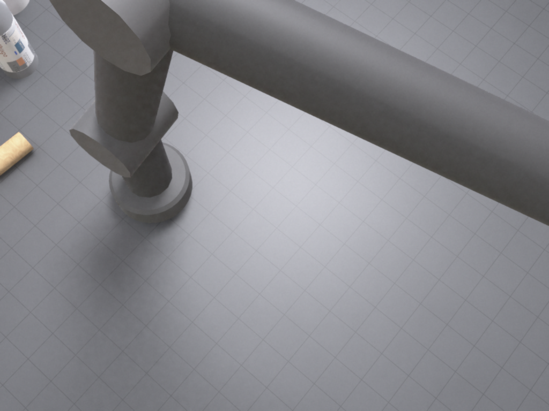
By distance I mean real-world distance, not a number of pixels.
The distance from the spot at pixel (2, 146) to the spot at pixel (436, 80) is 55.3 cm.
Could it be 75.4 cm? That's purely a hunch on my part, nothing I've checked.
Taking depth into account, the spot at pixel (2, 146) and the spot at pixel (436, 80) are 55.3 cm apart.
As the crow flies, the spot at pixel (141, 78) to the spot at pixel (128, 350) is 35 cm.
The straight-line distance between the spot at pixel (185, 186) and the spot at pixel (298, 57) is 39.2 cm.
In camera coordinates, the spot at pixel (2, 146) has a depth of 72.1 cm.
